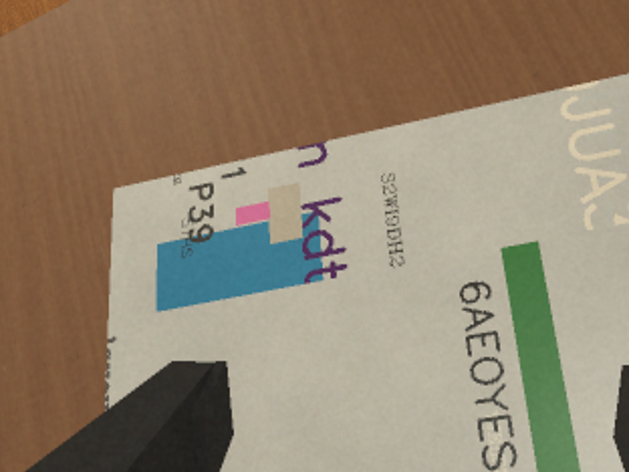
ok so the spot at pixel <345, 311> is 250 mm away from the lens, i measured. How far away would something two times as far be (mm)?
That comes to 500 mm.

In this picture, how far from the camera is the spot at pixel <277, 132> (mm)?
281 mm from the camera.

